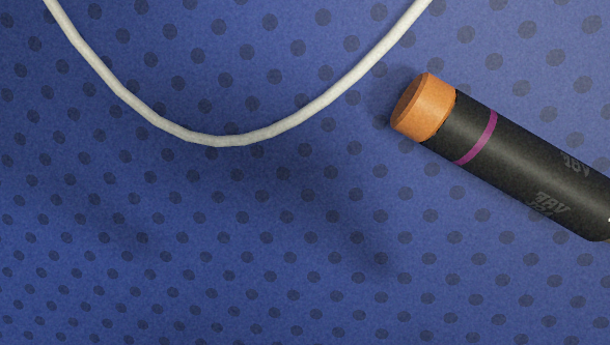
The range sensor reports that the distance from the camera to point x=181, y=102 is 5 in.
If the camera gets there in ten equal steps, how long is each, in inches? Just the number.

0.5

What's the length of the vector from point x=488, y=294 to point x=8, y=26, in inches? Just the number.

6.9

